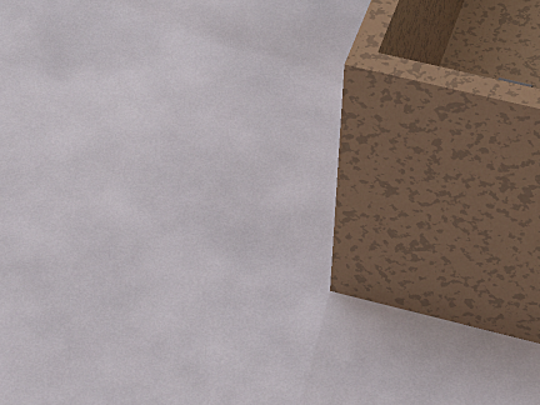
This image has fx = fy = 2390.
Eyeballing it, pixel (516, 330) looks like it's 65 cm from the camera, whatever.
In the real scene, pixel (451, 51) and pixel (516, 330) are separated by 15 cm, point to point.
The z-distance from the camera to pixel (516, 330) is 90 cm.
